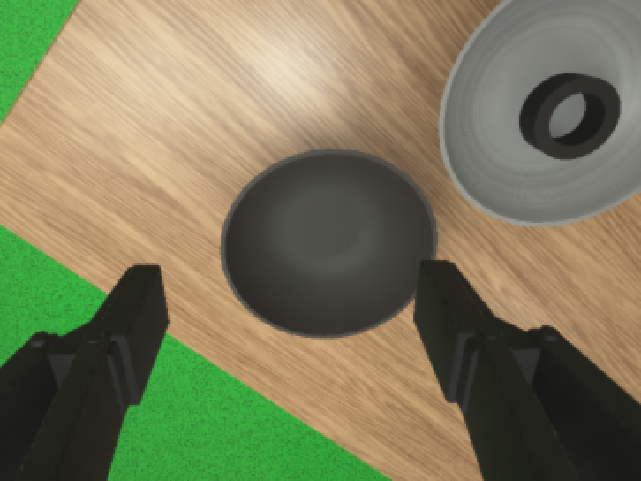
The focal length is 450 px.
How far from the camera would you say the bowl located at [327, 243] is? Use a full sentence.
The bowl located at [327, 243] sits 329 mm from the camera.
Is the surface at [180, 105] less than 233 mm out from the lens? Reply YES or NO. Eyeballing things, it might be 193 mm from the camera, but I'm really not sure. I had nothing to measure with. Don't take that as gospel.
NO
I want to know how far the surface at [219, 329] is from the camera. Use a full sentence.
The surface at [219, 329] has a depth from the camera of 364 mm.
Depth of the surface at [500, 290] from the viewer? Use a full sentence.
The distance from the camera to the surface at [500, 290] is 366 mm.
